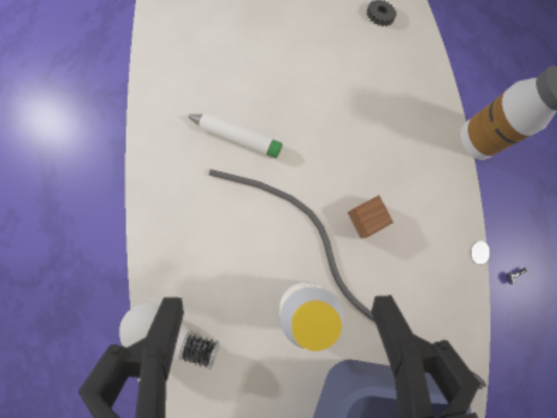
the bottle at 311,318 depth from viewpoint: 0.2 meters
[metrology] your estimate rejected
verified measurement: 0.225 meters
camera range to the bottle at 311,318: 0.225 meters
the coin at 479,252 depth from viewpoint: 0.332 meters
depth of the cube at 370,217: 0.309 meters
